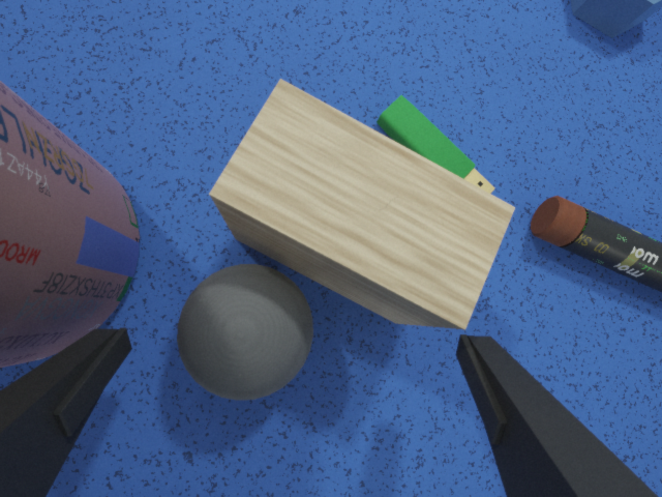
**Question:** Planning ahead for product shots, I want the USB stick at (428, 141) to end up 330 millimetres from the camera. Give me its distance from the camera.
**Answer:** 146 millimetres

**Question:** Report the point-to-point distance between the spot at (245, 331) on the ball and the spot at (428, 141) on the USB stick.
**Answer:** 101 millimetres

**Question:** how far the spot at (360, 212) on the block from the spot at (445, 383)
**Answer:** 85 millimetres

